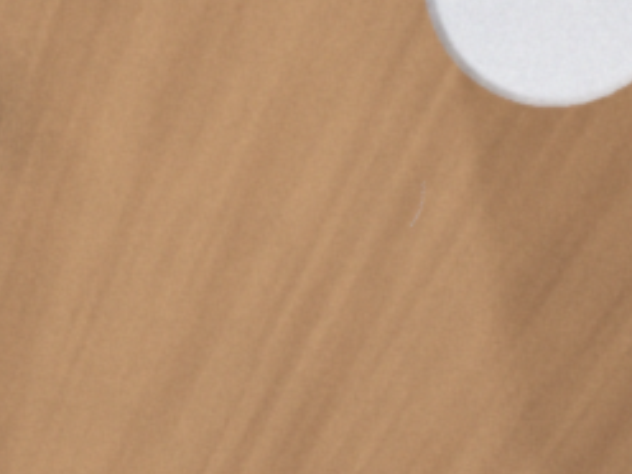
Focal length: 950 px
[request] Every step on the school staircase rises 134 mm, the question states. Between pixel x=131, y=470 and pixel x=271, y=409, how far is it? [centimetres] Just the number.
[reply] 3.1
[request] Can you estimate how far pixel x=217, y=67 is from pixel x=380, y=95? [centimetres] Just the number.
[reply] 2.4
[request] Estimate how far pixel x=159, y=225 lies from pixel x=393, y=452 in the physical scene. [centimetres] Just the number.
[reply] 5.7
